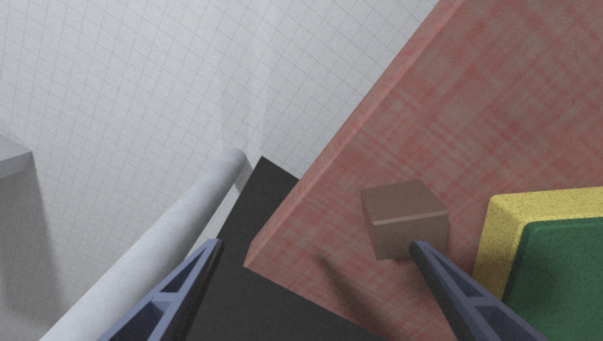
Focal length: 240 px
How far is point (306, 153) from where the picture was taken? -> roughly 869 mm
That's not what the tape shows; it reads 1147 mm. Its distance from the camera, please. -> 1147 mm
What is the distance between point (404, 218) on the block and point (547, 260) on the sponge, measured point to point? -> roughly 103 mm
